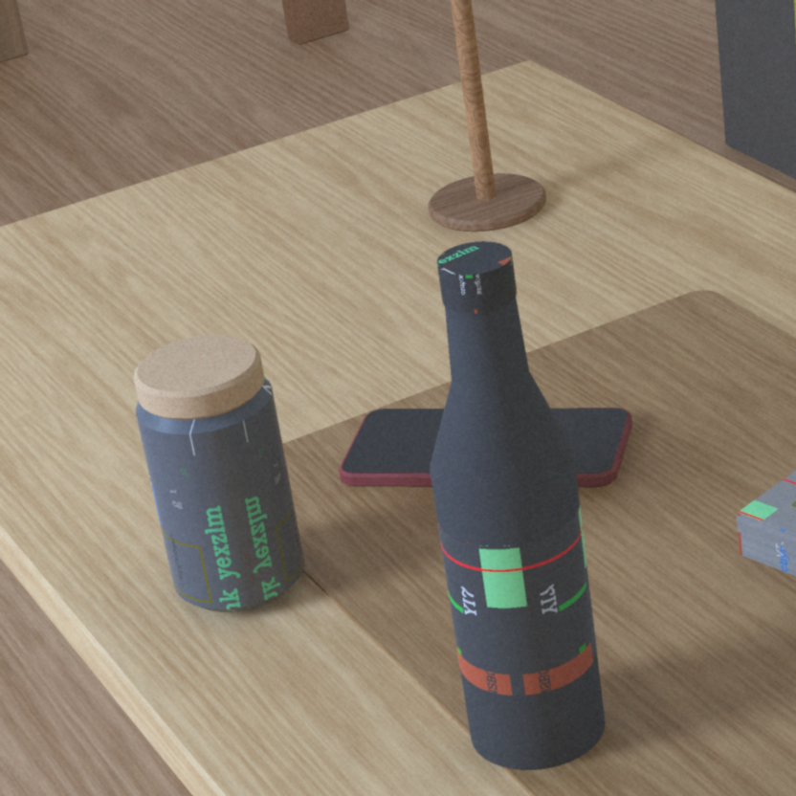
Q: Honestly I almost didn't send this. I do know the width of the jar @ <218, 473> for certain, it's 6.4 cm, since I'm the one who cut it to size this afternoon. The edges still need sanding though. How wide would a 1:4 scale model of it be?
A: 1.6 cm
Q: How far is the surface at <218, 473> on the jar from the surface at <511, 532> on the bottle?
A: approximately 20.6 cm
